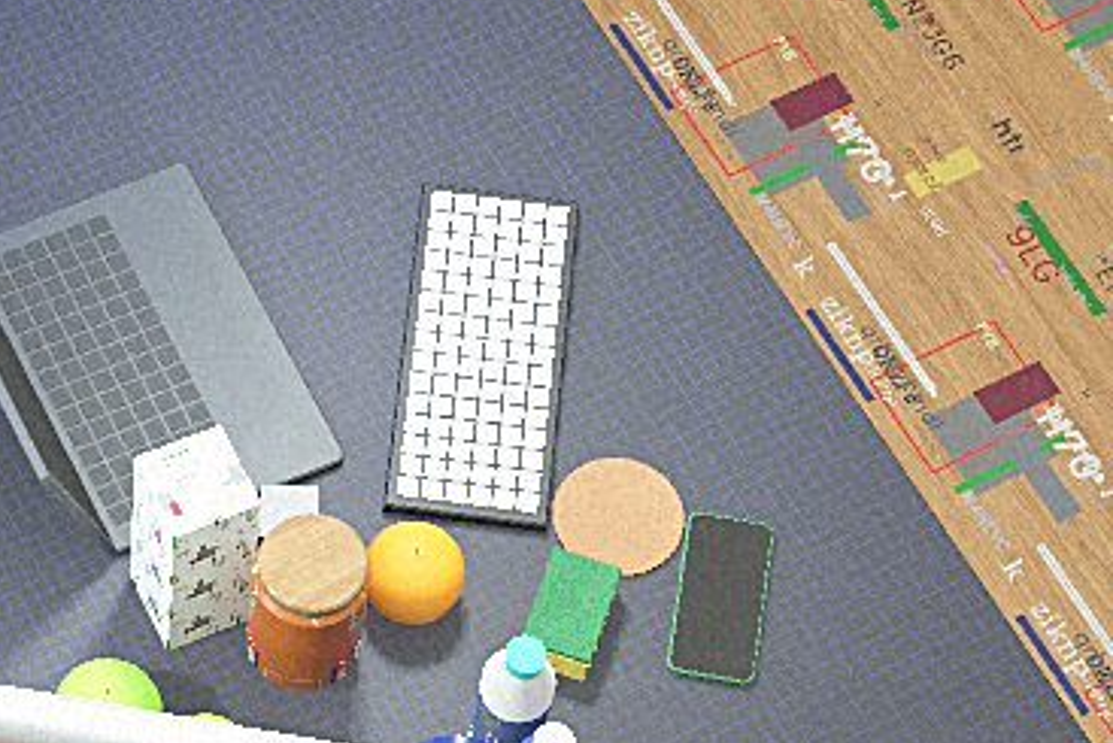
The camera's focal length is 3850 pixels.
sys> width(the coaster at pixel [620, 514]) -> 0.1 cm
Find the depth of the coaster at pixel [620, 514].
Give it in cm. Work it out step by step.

0.1 cm can't be right, so I'll go by the picture.
Real span ≈ 9.8 cm
Endpoints: (563, 488), (676, 538)
Span in the image = √((676 − 563)² + (538 − 488)²) = 124 px
Depth = focal length × real span / span in the image = 3850 × 9.8 / 124 = 304.3 cm
